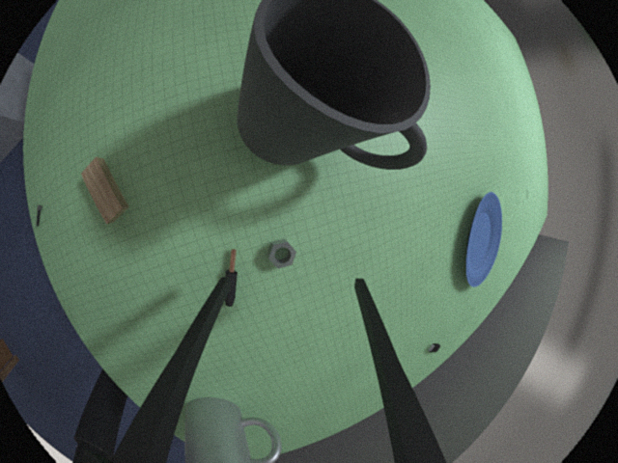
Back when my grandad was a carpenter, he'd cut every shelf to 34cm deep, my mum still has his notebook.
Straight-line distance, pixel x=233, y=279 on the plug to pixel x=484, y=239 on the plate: 39.9cm.
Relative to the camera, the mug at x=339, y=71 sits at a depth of 11.3cm.
